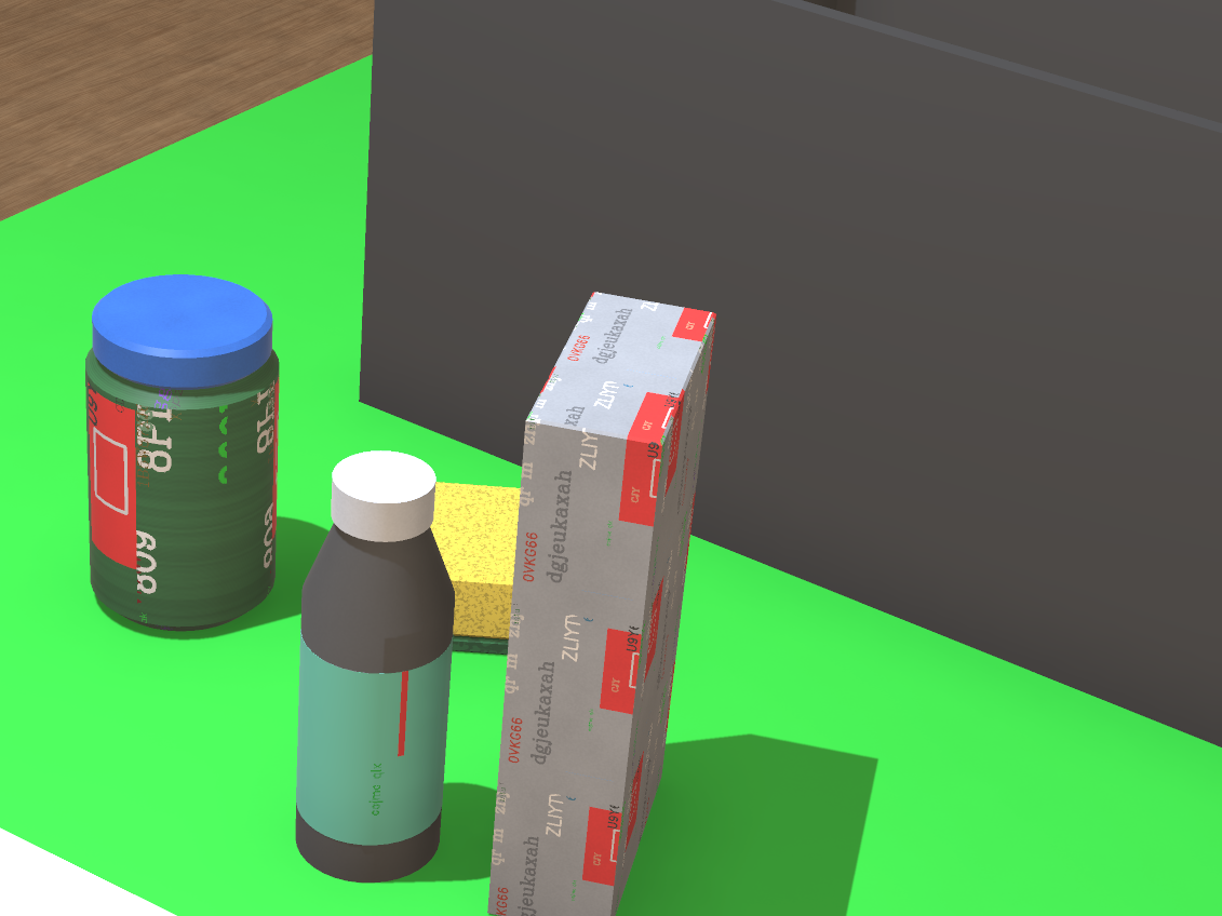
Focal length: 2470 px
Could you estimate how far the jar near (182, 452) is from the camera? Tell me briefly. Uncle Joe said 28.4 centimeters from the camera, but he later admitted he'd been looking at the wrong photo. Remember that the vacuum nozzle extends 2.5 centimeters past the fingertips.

Looks like 82.7 centimeters.

